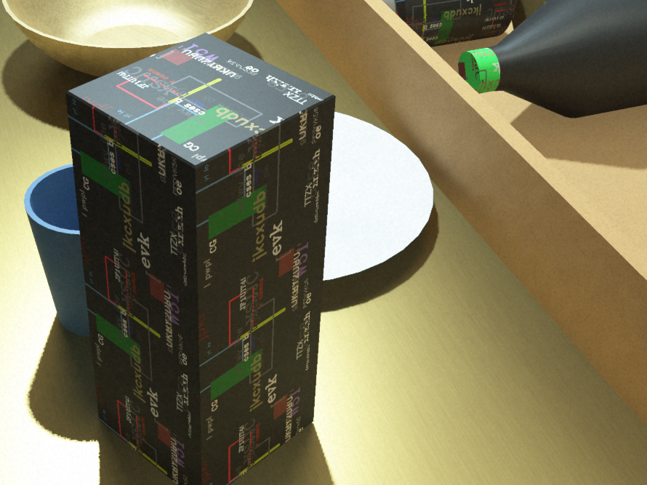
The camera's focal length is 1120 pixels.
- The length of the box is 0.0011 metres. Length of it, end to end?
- I think there's been a mix-up: it looks like 0.207 metres, not 0.0011 metres.
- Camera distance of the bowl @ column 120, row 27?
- 0.901 metres
